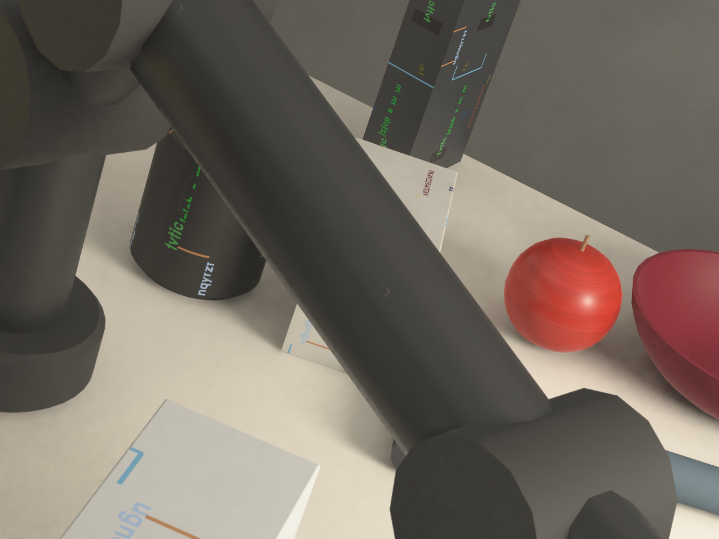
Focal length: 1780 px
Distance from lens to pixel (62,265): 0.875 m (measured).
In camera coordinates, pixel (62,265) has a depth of 0.875 m.
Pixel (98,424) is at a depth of 0.902 m.
